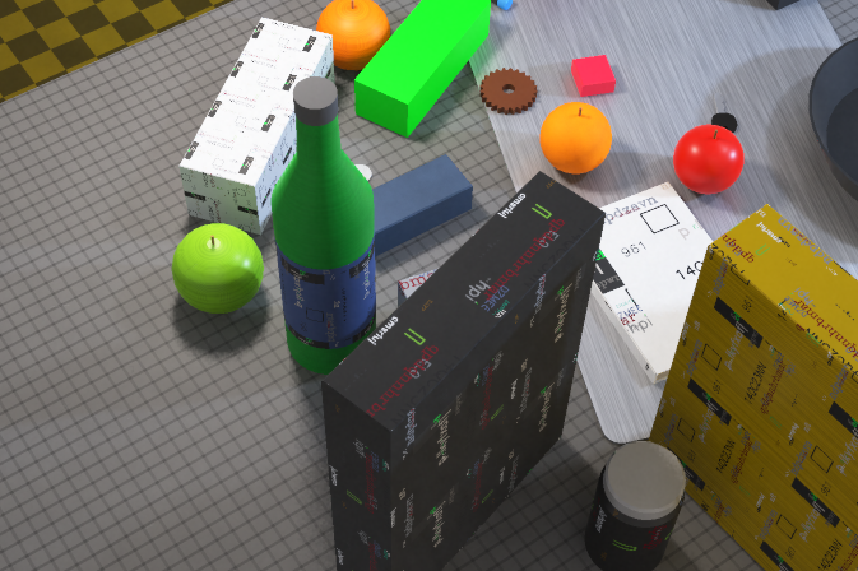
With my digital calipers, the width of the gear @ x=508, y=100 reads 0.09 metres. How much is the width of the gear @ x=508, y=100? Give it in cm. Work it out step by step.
Real size = 9.0 cm (as stated)
So the width is 9.0 cm.
